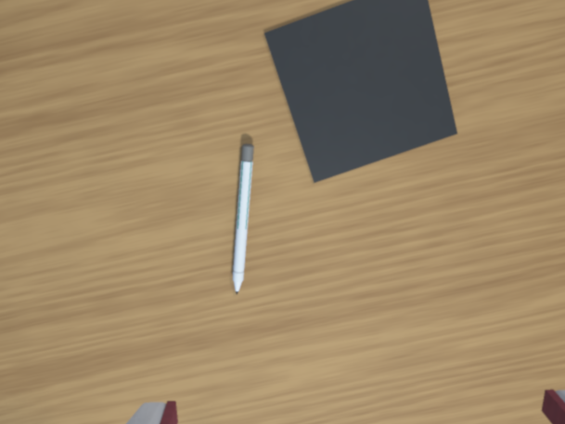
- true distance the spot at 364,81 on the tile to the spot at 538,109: 130 mm
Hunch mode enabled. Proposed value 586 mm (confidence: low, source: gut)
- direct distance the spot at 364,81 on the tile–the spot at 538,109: 130 mm
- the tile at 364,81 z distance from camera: 318 mm
